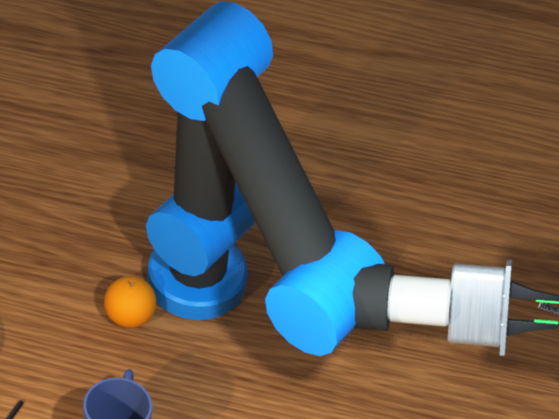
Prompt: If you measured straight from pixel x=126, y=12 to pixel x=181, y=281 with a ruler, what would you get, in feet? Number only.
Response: 1.8

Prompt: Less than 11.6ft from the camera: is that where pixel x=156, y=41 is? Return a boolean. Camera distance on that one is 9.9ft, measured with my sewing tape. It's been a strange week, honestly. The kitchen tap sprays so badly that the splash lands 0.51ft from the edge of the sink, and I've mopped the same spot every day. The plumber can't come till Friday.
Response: true

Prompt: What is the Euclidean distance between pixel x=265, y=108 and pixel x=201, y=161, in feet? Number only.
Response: 0.5

